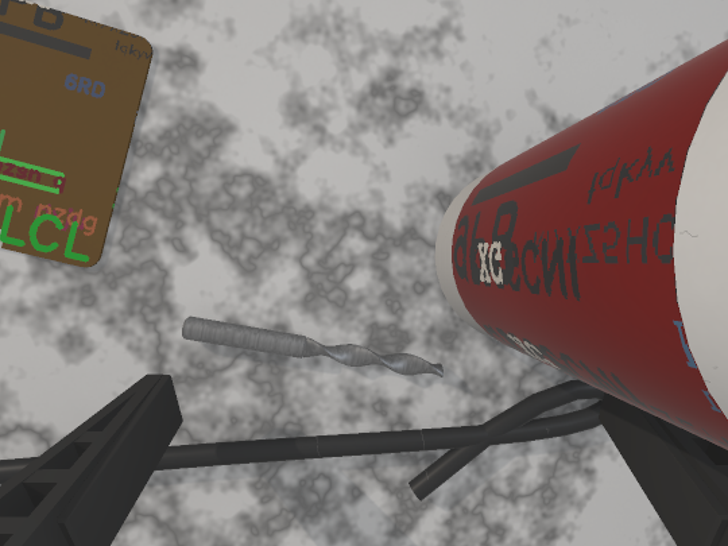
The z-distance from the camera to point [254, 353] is 10.6 cm.
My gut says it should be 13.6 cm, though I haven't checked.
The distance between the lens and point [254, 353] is 10.6 cm.
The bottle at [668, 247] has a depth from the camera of 3.4 cm.
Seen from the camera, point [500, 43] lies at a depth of 10.9 cm.
